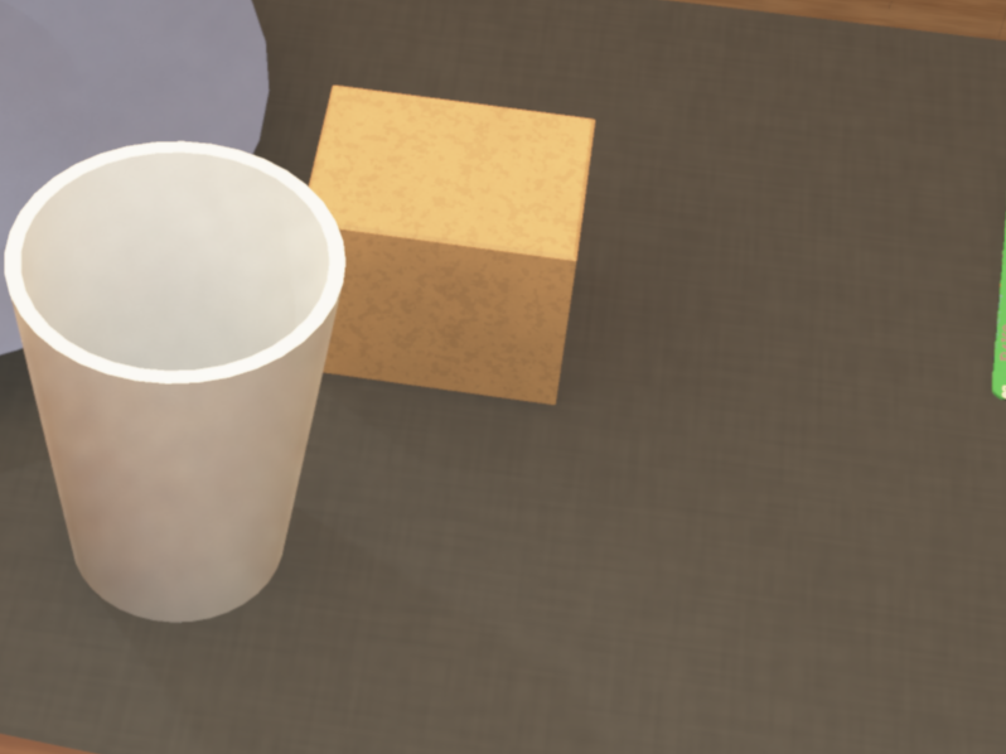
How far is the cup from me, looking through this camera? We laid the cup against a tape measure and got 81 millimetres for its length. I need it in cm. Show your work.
Real size ≈ 8.1 cm (given)
Endpoints: (146, 143), (255, 594)
Apparent size = √((255 − 146)² + (594 − 143)²) = 464 px
Focal length ≈ 2660 px
Distance from the camera = focal length × real size / apparent size = 2660 × 8.1 / 464 = 46.4 cm
